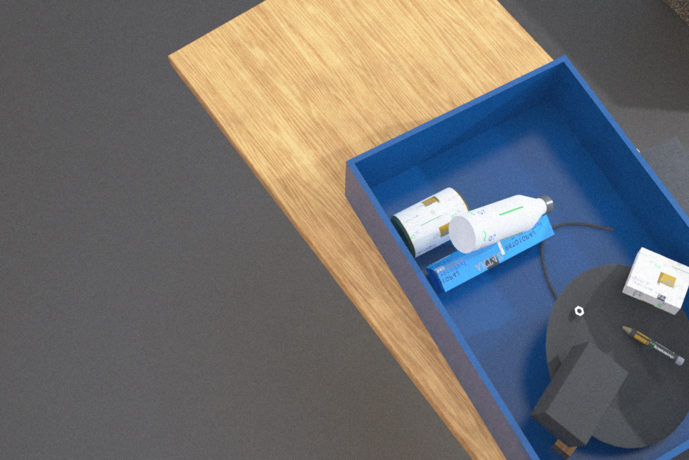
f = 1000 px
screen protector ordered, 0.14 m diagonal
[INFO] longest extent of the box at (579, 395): 0.13 m
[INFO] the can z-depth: 1.52 m
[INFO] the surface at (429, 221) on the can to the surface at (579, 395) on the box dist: 0.35 m
